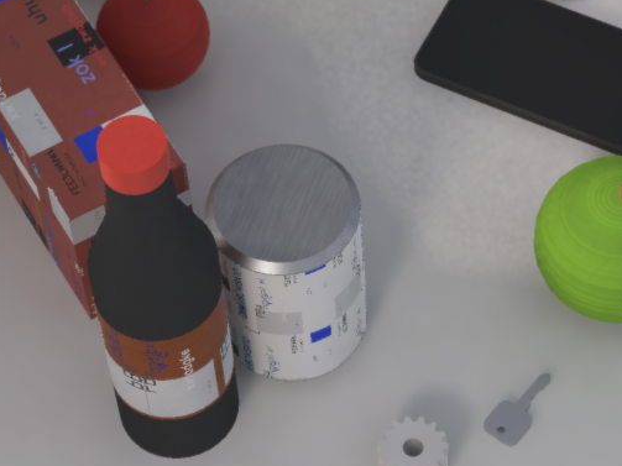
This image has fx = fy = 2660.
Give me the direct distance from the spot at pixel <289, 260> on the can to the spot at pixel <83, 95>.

Straight line: 15 centimeters.

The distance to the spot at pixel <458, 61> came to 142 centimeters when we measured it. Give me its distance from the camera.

I'll go with the given 142 centimeters.

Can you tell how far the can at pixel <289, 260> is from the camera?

It's 124 centimeters away.

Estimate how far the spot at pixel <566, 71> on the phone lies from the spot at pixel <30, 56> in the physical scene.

29 centimeters

